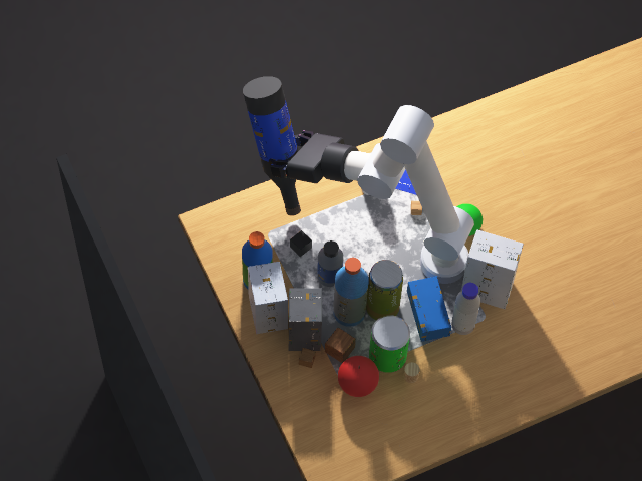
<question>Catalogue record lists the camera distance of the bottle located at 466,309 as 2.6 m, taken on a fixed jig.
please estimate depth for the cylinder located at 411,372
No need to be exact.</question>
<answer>2.6 m</answer>
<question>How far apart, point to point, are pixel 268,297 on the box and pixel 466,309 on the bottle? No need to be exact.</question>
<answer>0.3 m</answer>
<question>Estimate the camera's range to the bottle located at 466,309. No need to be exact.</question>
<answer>2.6 m</answer>
